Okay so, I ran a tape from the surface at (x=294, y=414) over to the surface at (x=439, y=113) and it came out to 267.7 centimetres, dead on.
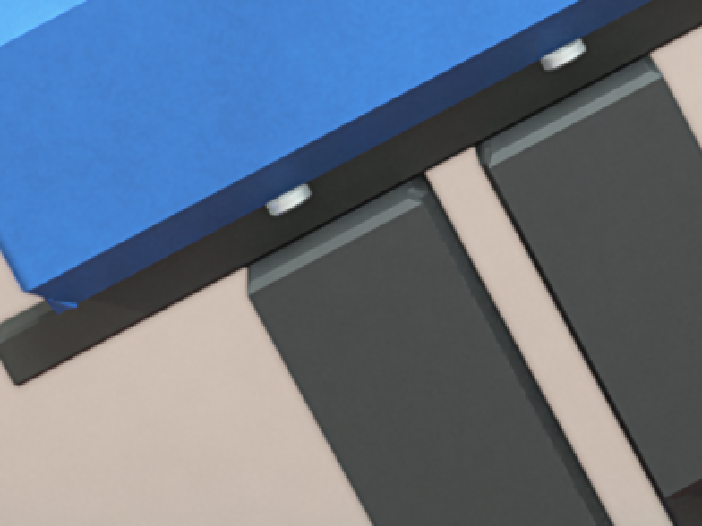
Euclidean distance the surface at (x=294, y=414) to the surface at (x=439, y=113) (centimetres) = 267.7
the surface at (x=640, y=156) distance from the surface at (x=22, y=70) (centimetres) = 6.8
